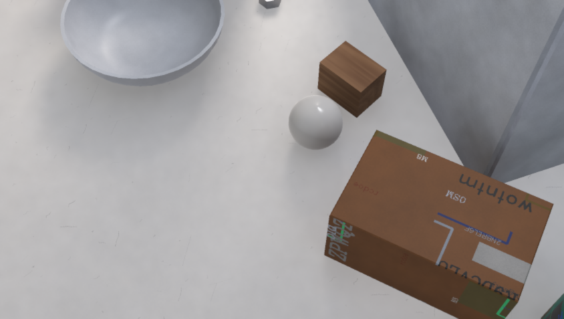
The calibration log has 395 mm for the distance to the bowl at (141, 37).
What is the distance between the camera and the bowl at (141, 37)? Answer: 395 mm
